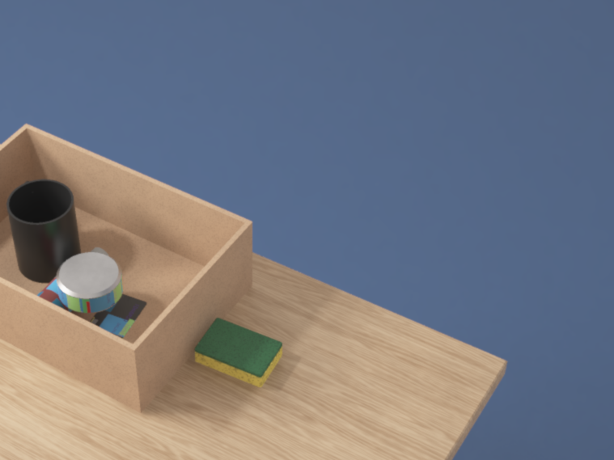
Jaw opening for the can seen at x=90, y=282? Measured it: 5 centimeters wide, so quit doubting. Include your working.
Physical size = 5.0 cm (your figure)
No estimate is needed, so the answer is 5.0 cm.
